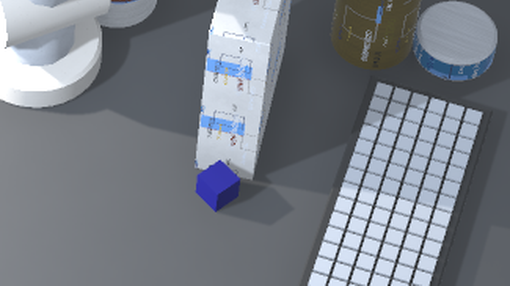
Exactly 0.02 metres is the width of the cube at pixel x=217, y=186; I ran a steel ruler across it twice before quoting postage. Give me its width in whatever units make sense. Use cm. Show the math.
True span = 2.0 cm, as given
There's nothing to calculate: the width is 2.0 cm.
